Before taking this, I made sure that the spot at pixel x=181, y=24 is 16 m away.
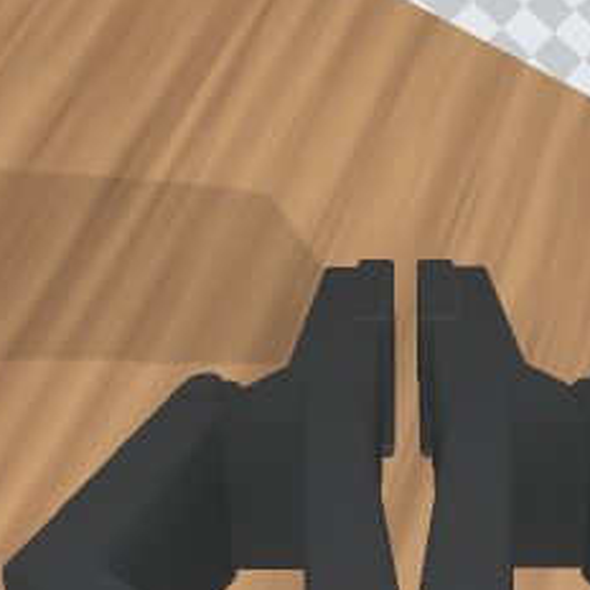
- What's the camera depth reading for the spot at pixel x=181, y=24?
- I think there's been a mix-up: it looks like 16.2 cm, not 16 m.
